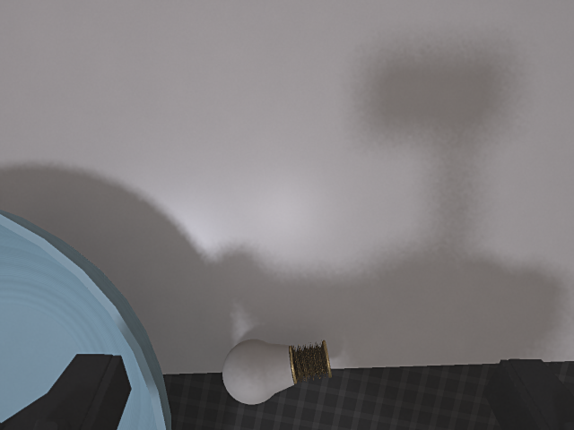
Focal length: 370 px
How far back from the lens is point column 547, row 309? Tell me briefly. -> Roughly 182 millimeters.
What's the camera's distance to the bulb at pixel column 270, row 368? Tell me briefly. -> It's roughly 160 millimeters from the lens.
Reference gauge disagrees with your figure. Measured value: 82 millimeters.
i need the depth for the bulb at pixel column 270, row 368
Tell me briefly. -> It's 82 millimeters away.
